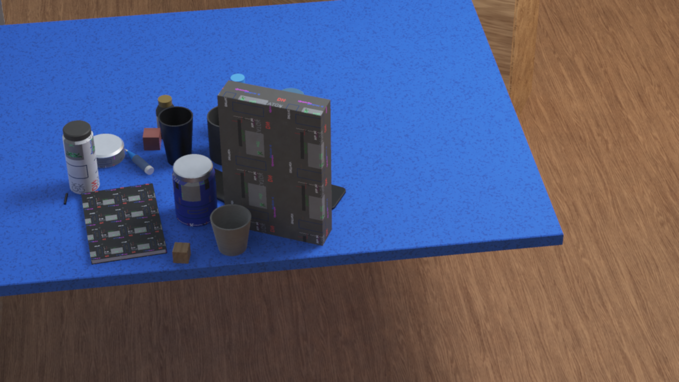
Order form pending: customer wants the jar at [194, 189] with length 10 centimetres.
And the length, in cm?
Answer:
15 centimetres
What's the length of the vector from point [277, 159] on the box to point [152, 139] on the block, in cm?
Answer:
44 centimetres
